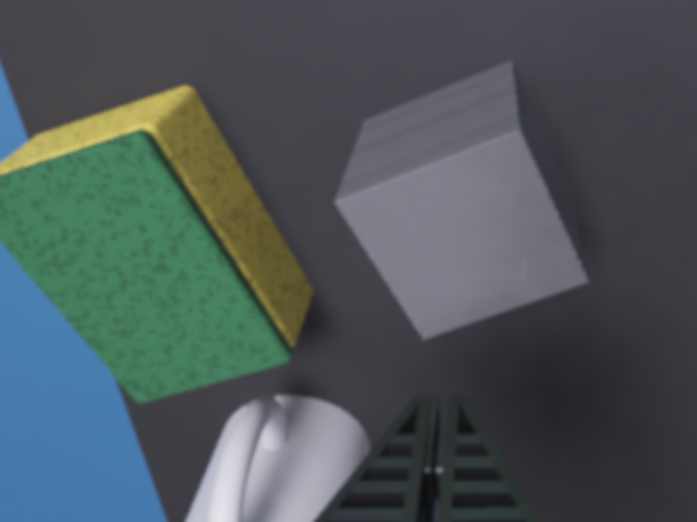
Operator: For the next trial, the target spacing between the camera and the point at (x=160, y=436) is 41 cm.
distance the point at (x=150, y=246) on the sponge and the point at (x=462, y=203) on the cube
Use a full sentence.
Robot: The straight-line distance between the point at (x=150, y=246) on the sponge and the point at (x=462, y=203) on the cube is 9.9 cm.
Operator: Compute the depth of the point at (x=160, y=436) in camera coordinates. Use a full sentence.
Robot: The distance between the lens and the point at (x=160, y=436) is 34.1 cm.
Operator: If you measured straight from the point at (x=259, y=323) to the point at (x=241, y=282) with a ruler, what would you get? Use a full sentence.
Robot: Going straight from the point at (x=259, y=323) to the point at (x=241, y=282) covers 1.6 cm.
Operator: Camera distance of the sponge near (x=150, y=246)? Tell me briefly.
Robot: The depth of the sponge near (x=150, y=246) is 22.5 cm.
